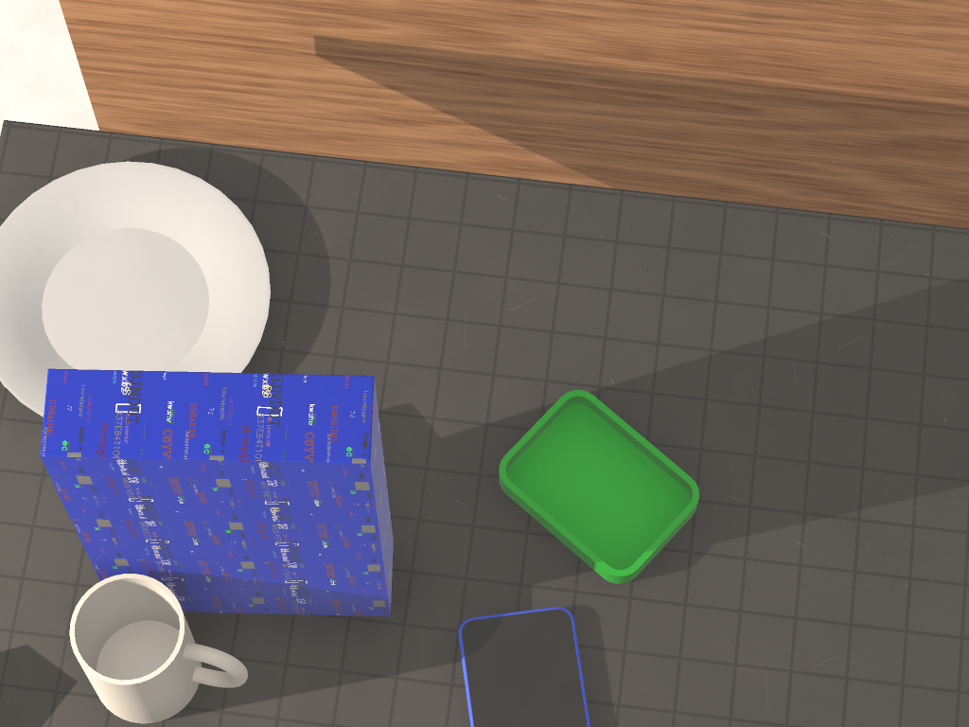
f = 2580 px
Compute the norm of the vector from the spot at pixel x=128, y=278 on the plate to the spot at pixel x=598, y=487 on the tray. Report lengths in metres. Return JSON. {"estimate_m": 0.35}
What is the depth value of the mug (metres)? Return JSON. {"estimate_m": 1.65}
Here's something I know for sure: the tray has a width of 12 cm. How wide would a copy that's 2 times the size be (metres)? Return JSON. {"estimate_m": 0.24}
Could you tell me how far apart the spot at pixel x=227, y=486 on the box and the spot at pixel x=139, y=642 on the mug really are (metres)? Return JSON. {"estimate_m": 0.27}
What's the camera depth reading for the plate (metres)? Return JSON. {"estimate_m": 1.79}
